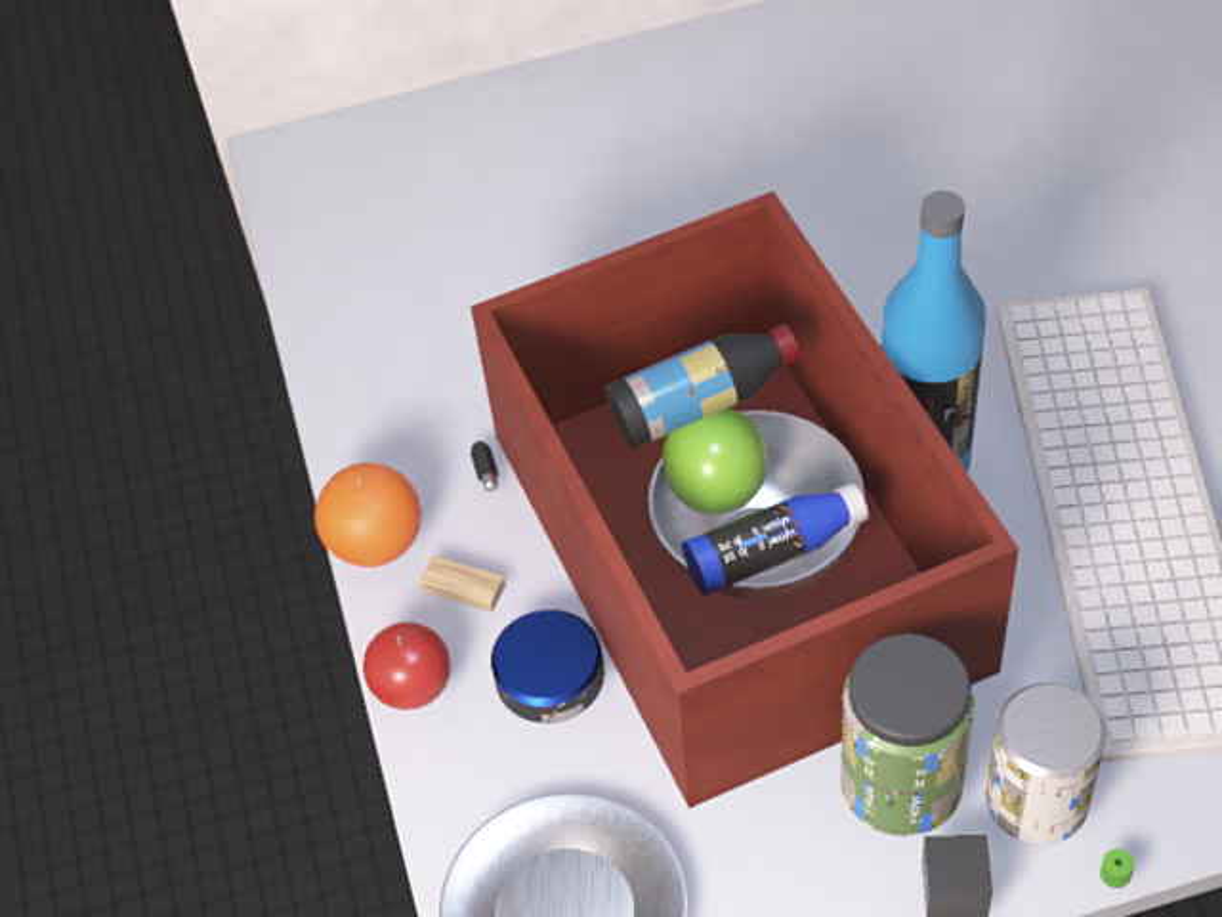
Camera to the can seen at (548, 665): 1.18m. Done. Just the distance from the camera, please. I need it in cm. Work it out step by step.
Distance = 118.0 cm (given)
There's nothing to calculate: the depth is 118.0 cm.
